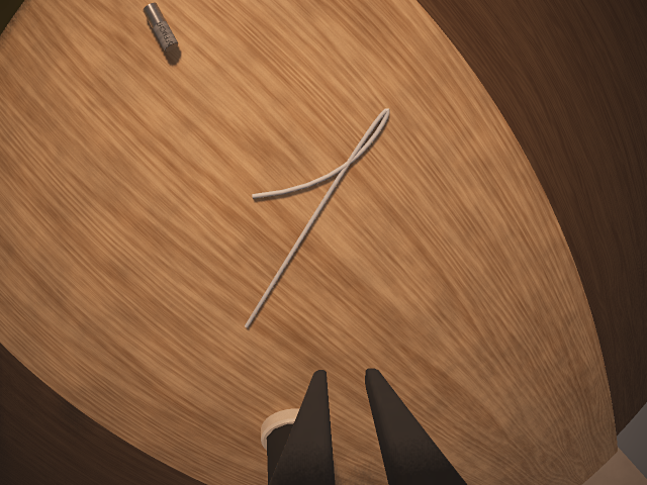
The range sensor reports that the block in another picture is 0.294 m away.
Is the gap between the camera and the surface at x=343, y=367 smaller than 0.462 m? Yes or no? yes
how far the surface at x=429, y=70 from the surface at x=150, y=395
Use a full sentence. A straight line from the surface at x=429, y=70 to the surface at x=150, y=395 would be 0.49 m long.
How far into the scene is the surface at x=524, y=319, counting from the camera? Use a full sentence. The surface at x=524, y=319 is at a depth of 0.413 m.
